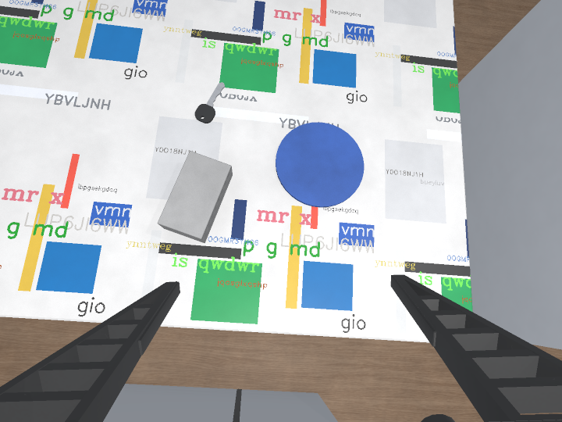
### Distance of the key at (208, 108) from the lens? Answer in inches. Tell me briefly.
About 15.7 in from the camera.

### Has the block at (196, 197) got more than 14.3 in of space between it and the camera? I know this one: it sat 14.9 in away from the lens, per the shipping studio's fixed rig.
yes

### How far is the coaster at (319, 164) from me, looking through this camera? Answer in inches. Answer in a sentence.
That's 17 in.

